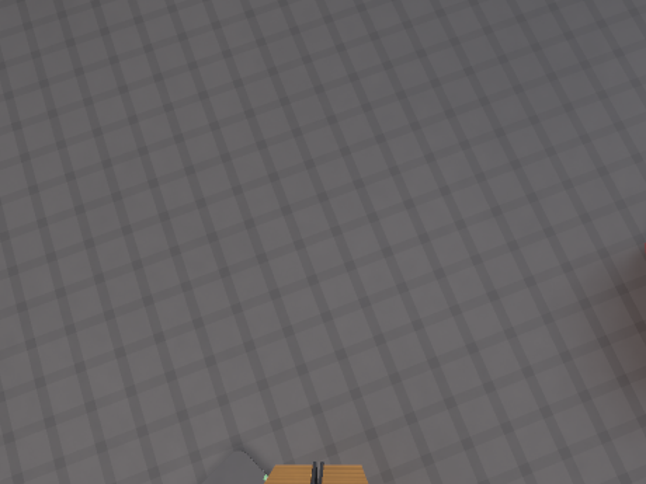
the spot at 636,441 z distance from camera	167 millimetres.
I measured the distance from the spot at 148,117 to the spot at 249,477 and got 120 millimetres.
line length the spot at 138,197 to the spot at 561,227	133 millimetres.
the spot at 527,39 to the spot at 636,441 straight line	133 millimetres.
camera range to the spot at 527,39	211 millimetres.
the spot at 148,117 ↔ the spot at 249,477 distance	120 millimetres.
